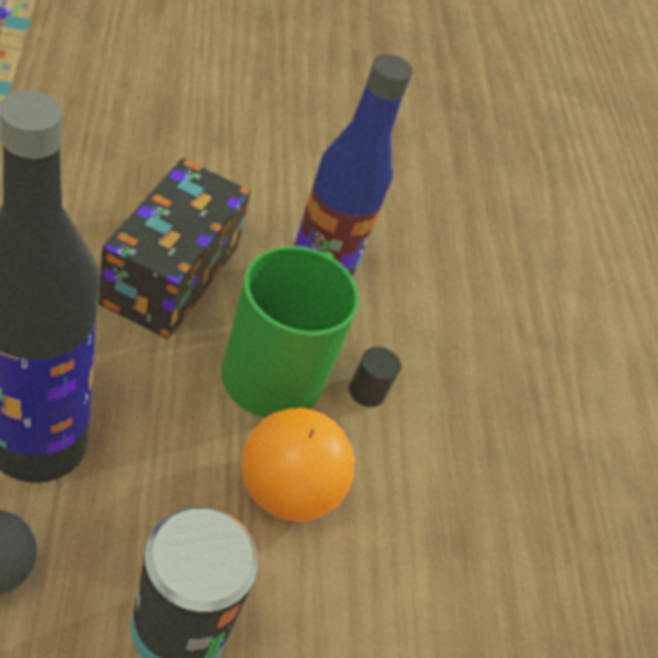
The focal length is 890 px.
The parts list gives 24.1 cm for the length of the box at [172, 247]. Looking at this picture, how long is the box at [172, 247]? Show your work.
Physical size = 24.1 cm (from the question)
Answer: 24.1 cm
